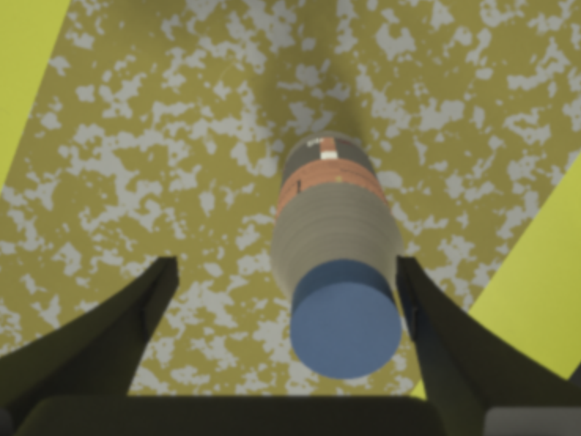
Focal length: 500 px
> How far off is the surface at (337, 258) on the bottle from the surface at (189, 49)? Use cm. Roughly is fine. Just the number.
15
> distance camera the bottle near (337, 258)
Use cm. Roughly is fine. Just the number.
14
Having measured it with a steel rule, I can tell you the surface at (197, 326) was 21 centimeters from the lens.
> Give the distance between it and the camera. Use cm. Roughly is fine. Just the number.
21
